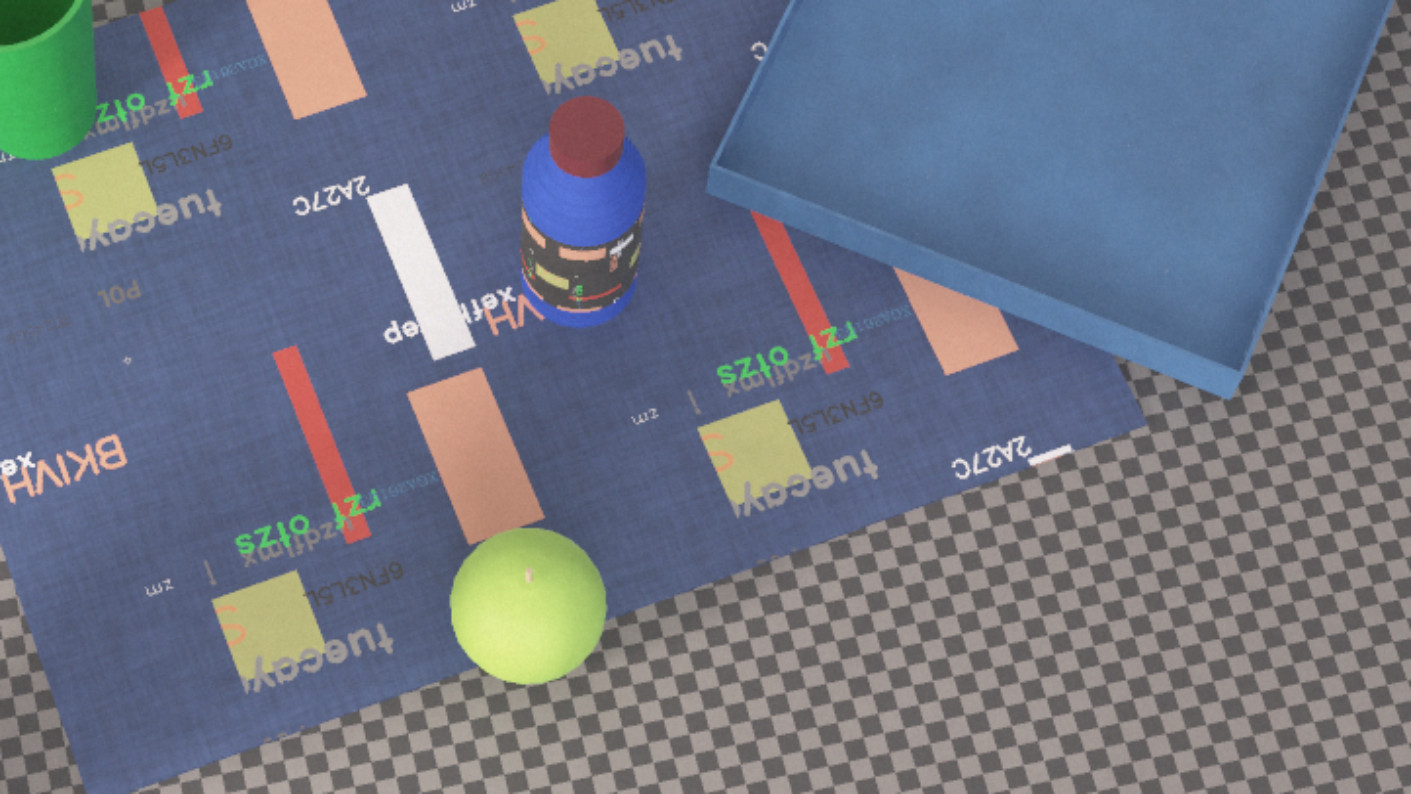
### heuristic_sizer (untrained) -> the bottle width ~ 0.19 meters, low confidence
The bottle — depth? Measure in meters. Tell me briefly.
1.151 meters, roughly.

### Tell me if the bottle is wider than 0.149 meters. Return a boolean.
False

